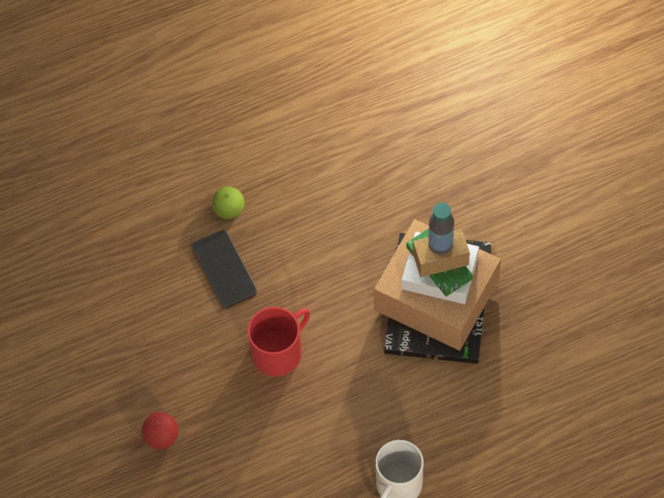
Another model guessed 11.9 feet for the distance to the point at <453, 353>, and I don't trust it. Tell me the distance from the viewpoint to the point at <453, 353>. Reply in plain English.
12.3 feet or so.
